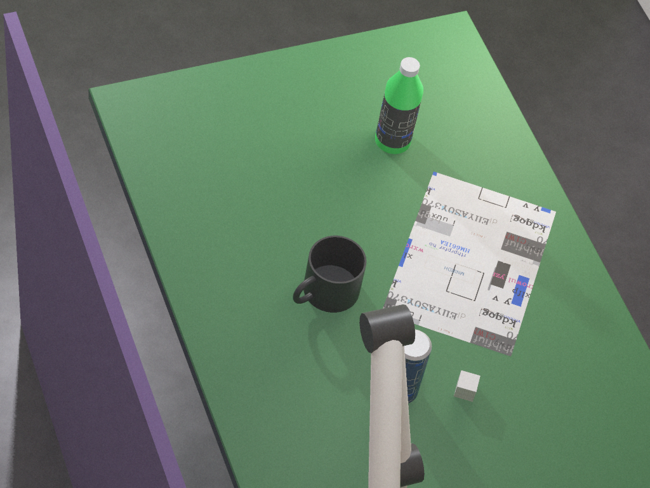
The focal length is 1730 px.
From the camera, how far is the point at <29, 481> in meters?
approximately 3.19m

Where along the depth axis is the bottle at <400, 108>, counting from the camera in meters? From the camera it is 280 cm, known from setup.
2.8m

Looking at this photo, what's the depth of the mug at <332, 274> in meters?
approximately 2.74m

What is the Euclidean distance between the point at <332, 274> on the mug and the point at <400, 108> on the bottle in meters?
approximately 0.29m

